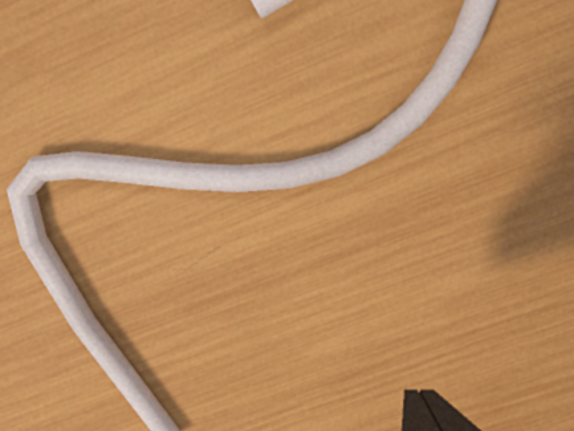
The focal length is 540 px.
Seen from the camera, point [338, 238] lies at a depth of 5.8 in.
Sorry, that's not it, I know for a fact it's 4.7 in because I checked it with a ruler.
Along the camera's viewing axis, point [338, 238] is 4.7 in out.
